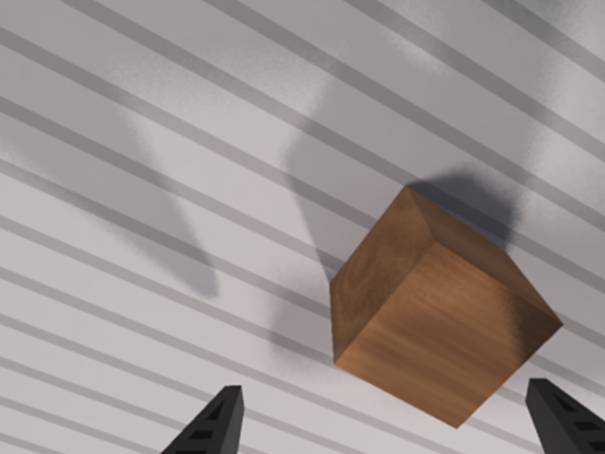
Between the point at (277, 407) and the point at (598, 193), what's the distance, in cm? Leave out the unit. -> 10
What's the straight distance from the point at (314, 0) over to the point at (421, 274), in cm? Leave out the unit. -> 5.7
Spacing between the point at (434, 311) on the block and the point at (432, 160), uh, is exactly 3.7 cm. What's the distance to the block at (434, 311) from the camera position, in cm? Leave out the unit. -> 8.9
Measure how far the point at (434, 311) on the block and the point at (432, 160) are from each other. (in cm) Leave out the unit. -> 3.7
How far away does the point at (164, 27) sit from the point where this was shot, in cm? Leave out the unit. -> 10.1
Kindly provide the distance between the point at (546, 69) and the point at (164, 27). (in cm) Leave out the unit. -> 7.8
